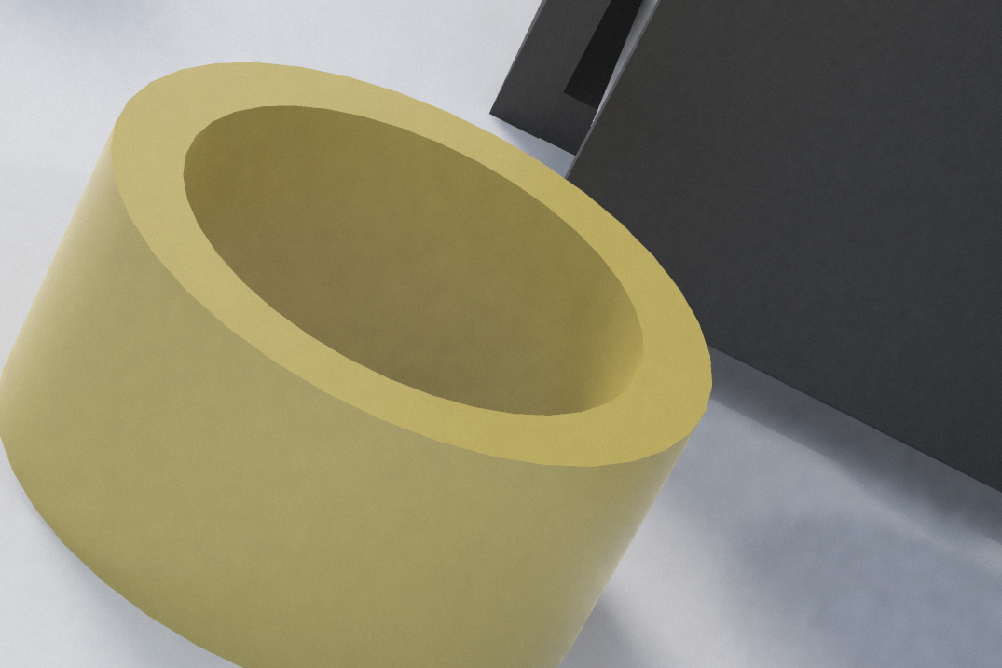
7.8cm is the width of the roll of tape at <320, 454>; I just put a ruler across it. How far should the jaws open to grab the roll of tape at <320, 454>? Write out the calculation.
True span = 7.8 cm (your figure)
So the width is 7.8 cm.
